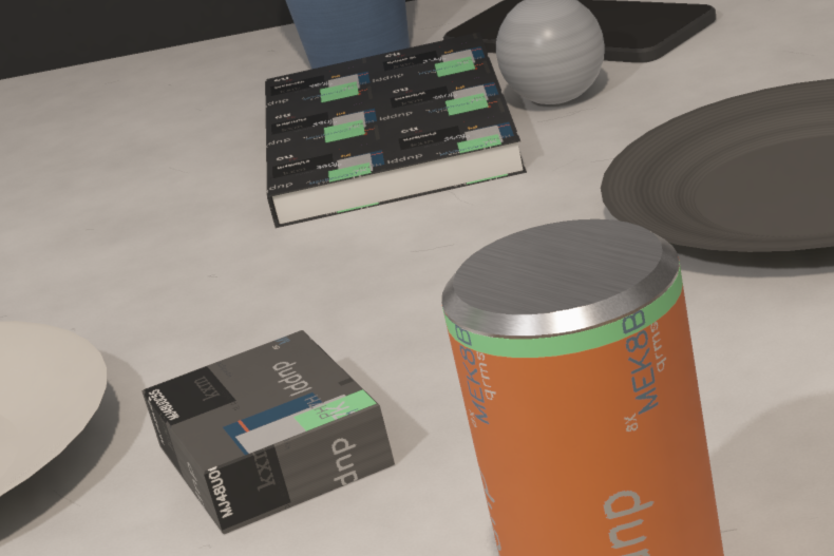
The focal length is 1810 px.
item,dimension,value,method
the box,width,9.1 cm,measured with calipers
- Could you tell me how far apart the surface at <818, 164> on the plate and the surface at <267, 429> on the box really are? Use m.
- Approximately 0.368m.
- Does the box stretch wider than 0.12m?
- No.
